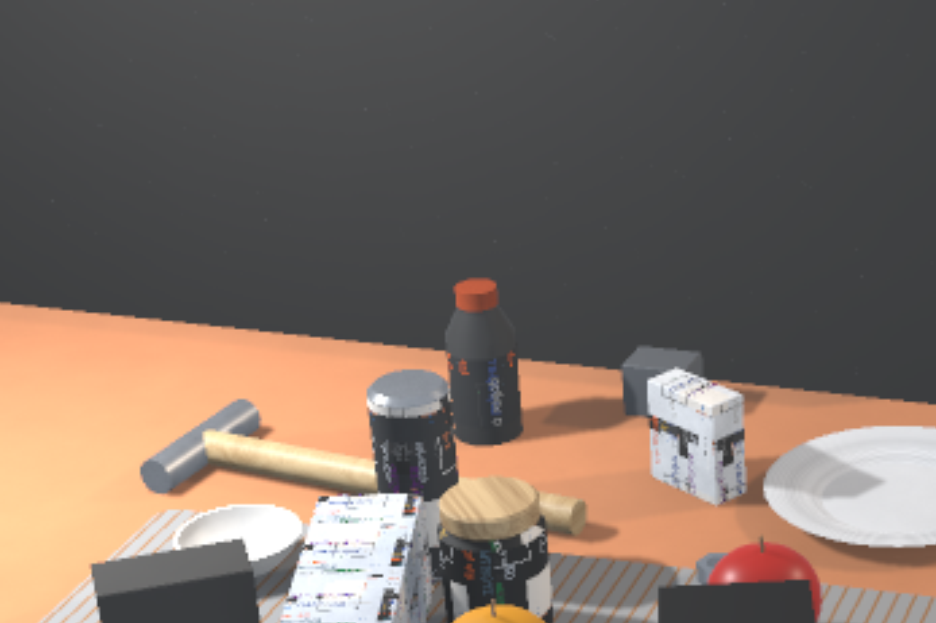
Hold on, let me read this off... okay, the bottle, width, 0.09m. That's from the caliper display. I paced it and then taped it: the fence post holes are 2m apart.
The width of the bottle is 0.09m.
